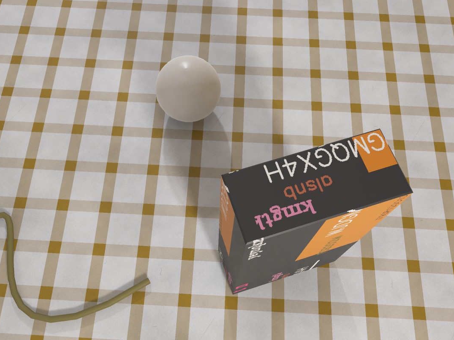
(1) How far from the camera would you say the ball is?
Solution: about 0.37 metres
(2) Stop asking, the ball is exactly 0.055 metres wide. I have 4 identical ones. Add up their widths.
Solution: 0.22 metres
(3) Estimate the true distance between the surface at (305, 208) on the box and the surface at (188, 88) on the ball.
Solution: about 0.186 metres
